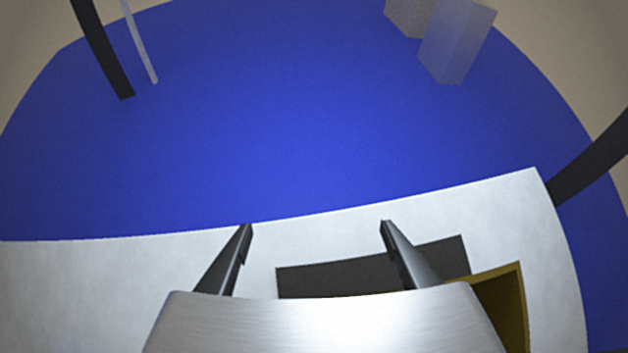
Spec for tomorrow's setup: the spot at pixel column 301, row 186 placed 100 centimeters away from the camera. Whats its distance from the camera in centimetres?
~121.5 centimeters
